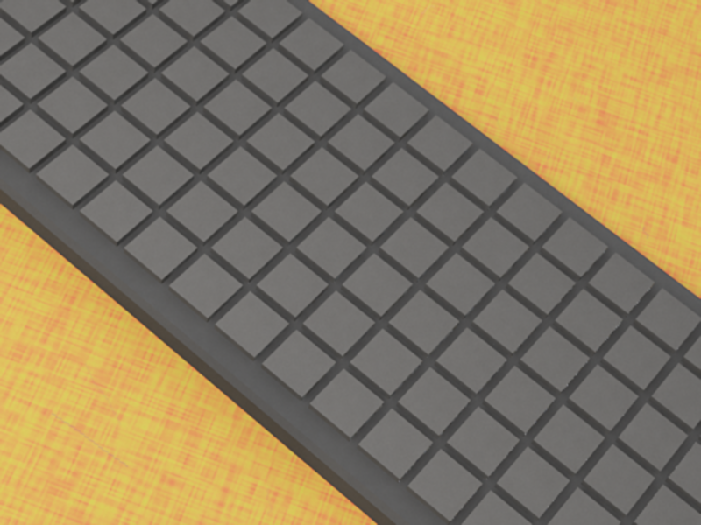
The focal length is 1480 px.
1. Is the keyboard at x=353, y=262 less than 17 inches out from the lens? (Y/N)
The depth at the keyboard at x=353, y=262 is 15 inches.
Y
